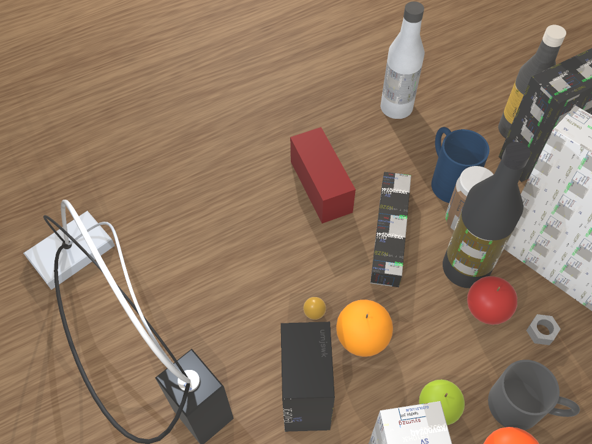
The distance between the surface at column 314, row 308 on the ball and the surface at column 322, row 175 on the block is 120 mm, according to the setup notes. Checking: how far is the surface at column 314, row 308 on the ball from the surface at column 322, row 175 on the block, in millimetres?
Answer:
120
